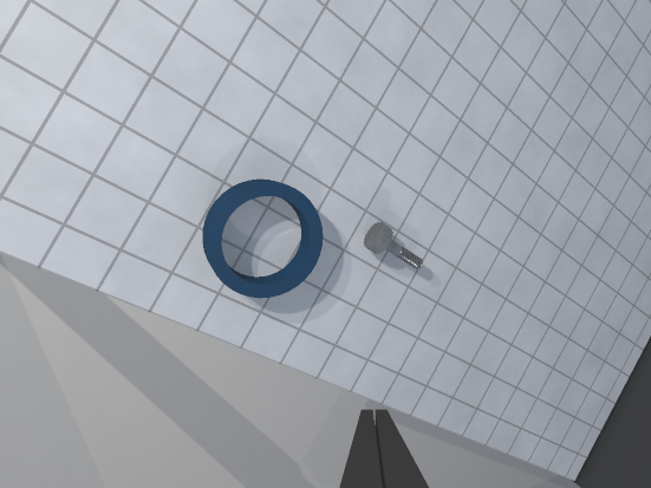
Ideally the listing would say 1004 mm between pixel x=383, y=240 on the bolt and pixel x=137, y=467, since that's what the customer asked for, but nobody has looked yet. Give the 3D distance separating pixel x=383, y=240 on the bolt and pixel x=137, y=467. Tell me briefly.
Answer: Taking depth into account, pixel x=383, y=240 on the bolt and pixel x=137, y=467 are 1257 mm apart.
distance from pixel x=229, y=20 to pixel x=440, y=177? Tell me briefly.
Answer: The straight-line distance between pixel x=229, y=20 and pixel x=440, y=177 is 246 mm.
